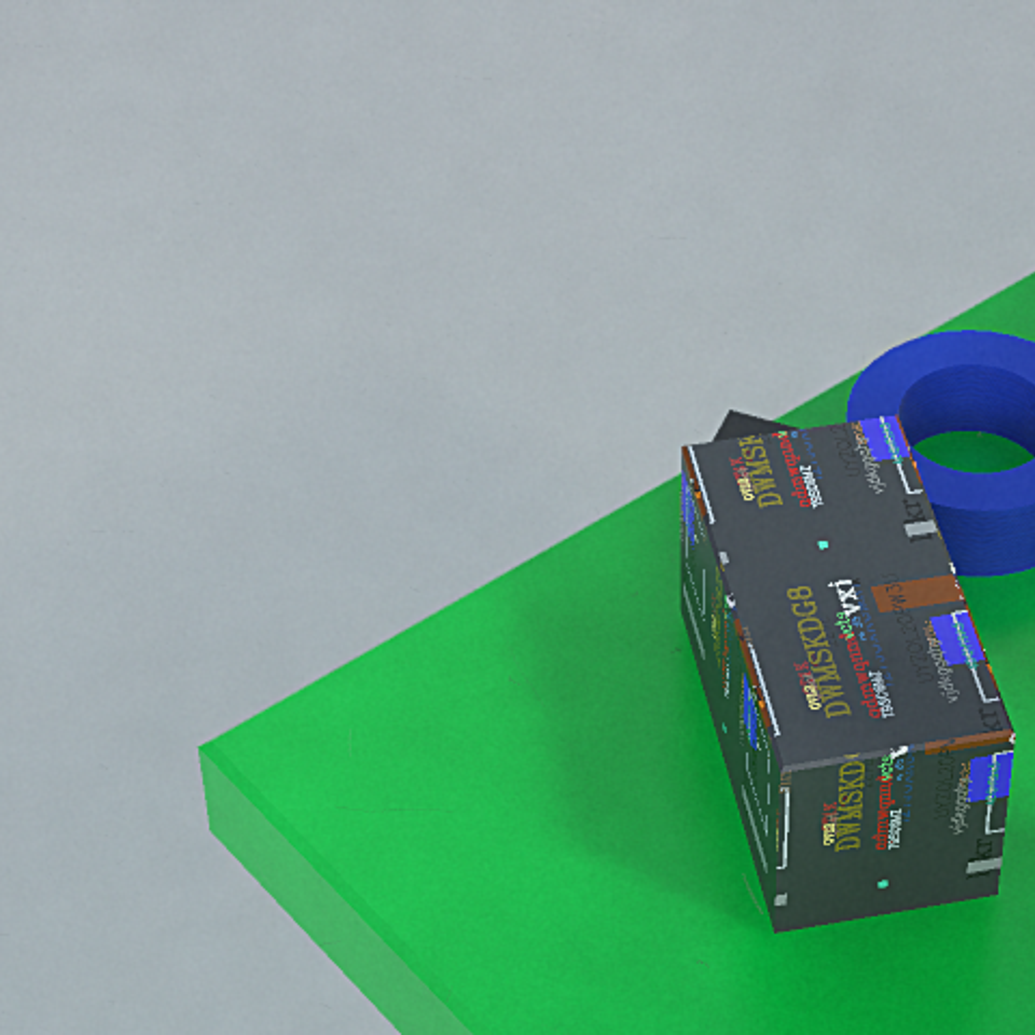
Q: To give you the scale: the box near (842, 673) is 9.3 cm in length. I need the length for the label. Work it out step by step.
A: Actual span ~ 9.3 cm, as given
There's nothing to calculate: the length is 9.3 cm.
